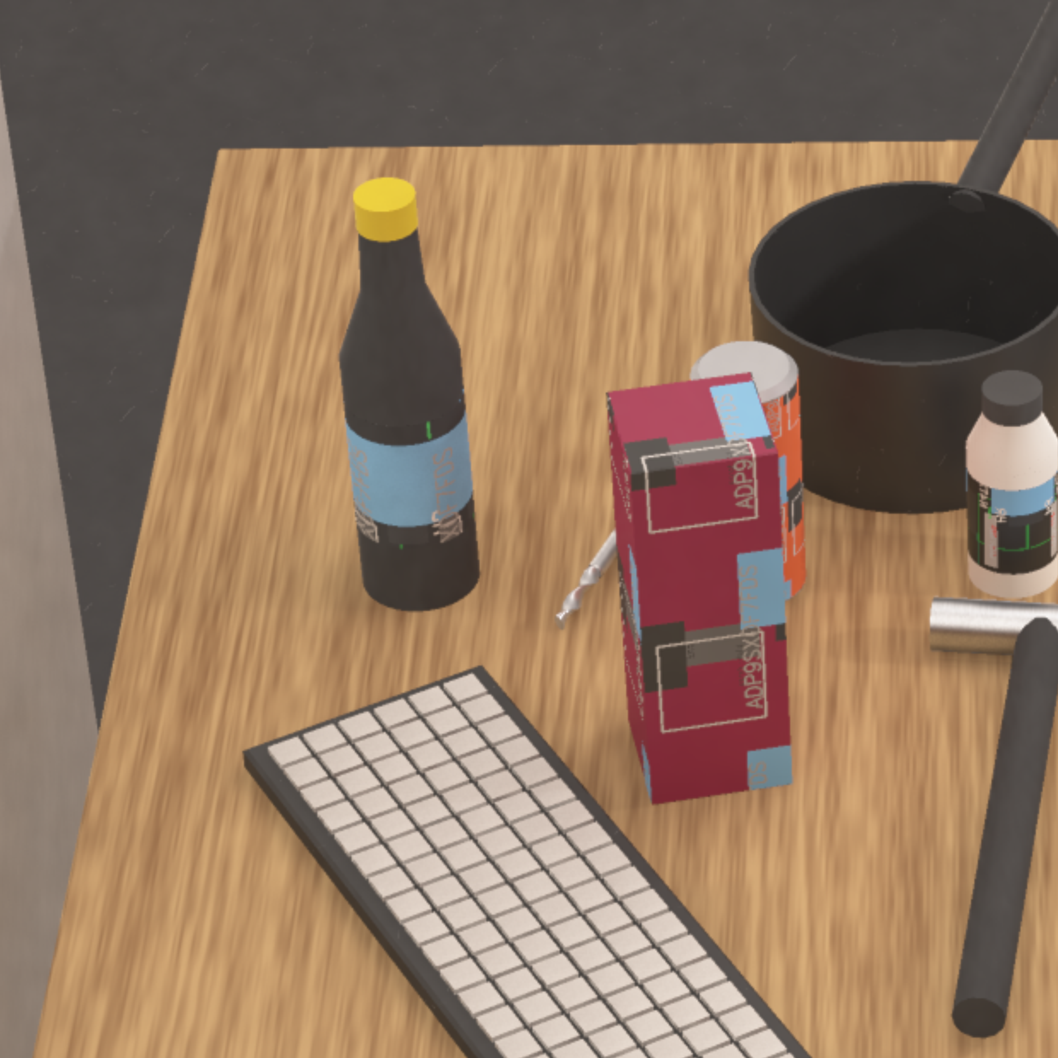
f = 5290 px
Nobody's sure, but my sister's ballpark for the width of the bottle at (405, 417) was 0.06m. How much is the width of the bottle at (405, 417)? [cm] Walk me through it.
Depth ≈ 260.5 cm
Endpoints: (344, 399), (463, 388)
Span in pixels = √((463 − 344)² + (399 − 388)²) = 120 px
Physical span = depth × span in pixels ÷ focal length = 260.5 × 120 ÷ 5290 = 5.9 cm
